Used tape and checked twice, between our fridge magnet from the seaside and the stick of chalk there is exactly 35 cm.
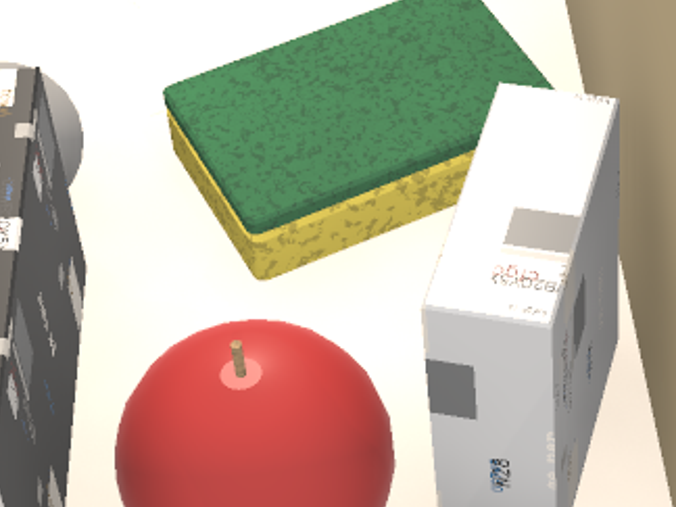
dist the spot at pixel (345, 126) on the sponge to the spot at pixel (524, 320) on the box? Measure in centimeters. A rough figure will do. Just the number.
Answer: 15
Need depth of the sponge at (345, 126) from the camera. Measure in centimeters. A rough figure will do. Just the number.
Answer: 65
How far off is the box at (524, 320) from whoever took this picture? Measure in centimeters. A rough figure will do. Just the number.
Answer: 51
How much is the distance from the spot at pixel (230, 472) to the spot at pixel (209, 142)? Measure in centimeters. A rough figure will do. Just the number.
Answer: 14
